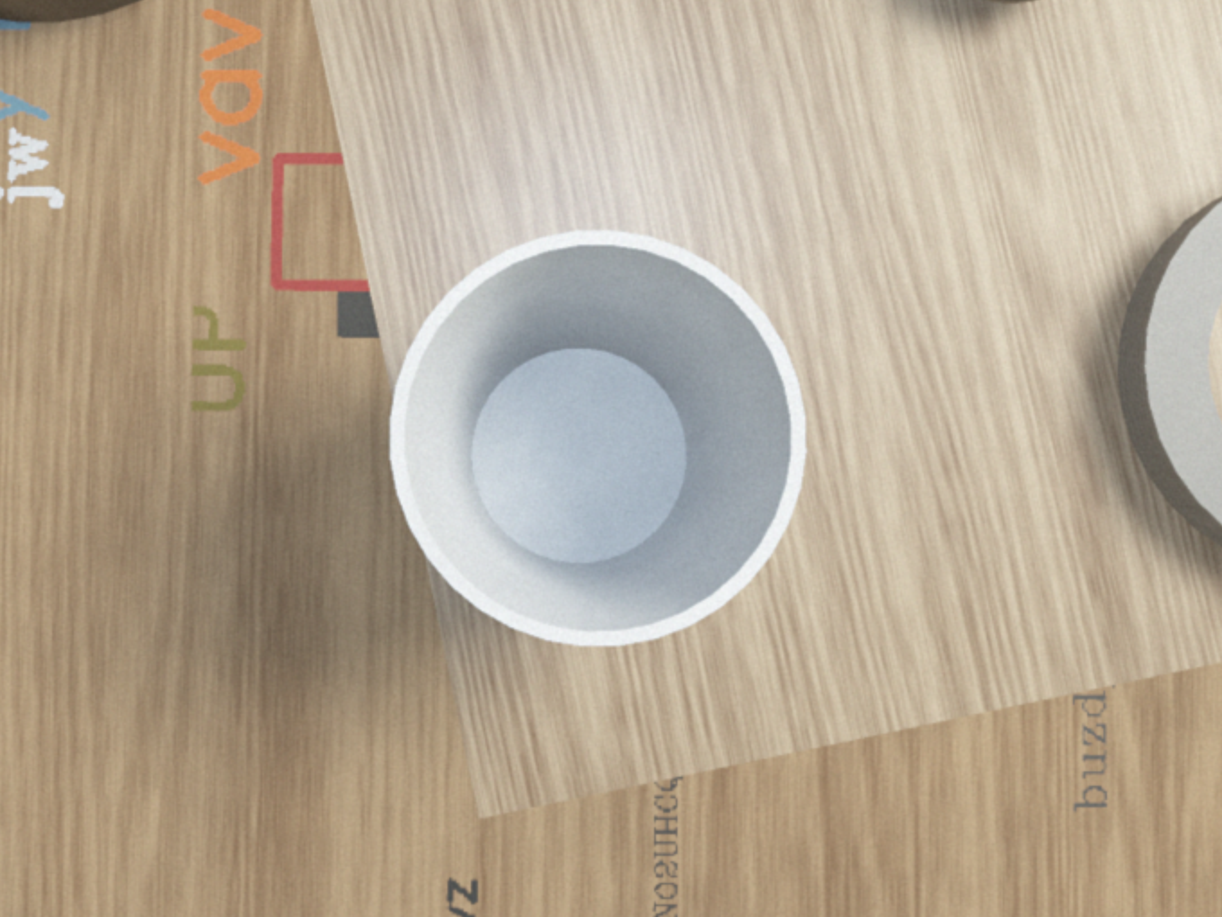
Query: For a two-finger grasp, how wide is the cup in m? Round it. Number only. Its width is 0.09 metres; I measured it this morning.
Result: 0.09
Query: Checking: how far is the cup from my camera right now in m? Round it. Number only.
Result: 0.56
